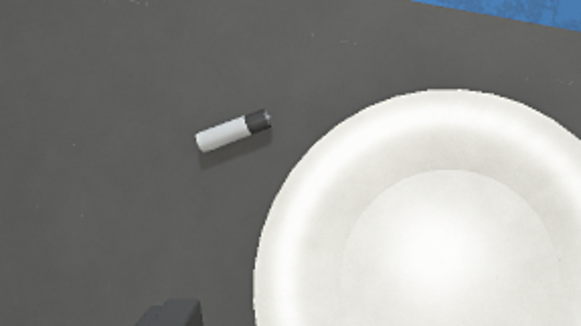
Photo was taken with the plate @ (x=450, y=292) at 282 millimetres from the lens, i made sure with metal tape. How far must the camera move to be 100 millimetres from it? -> 182 millimetres
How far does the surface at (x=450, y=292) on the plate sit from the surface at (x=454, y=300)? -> About 4 millimetres
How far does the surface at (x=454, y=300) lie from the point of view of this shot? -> About 281 millimetres
